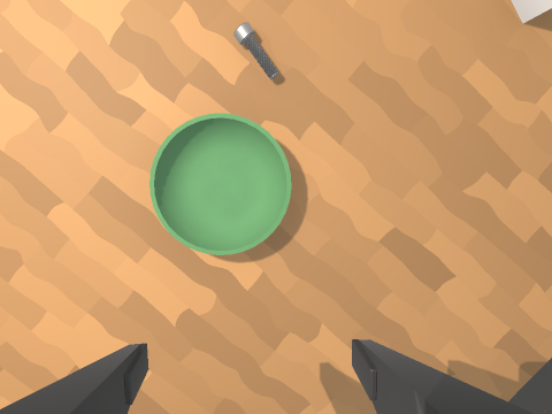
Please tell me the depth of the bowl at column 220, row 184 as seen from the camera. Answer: About 24.4 centimetres.
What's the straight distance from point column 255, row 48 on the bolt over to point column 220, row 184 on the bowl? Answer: About 9.4 centimetres.
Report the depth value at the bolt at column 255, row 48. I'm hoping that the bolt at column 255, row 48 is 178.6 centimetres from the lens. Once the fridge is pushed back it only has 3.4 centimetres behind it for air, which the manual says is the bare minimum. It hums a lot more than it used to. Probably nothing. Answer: About 23.3 centimetres.
